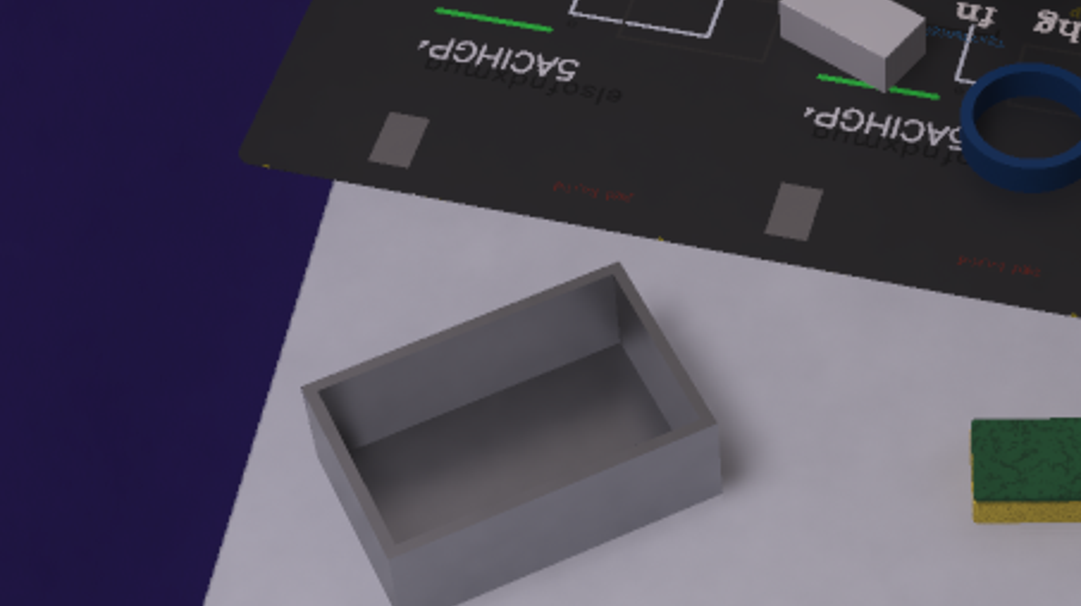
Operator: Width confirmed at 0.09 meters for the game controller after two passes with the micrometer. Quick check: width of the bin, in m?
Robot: 0.21 meters
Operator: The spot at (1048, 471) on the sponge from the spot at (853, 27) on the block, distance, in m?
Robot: 0.37 meters
